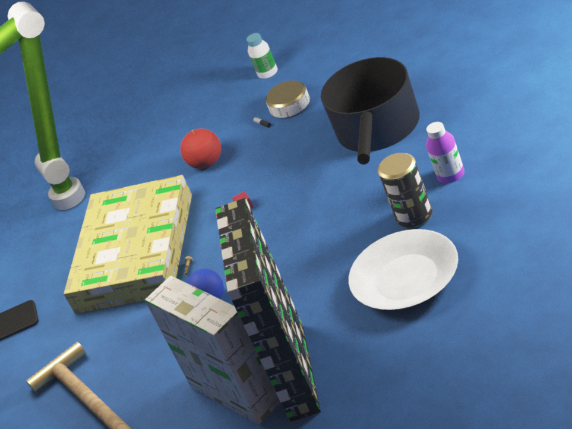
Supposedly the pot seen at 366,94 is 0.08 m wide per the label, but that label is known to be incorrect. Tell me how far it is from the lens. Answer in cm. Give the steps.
Actual size ≈ 16.4 cm
Edges: (331, 125), (413, 90)
Size in pixels = √((413 − 331)² + (125 − 90)²) = 89 px
Focal length ≈ 1480 px
Distance from the camera = focal length × actual size / size in pixels = 1480 × 16.4 / 89 = 272.7 cm
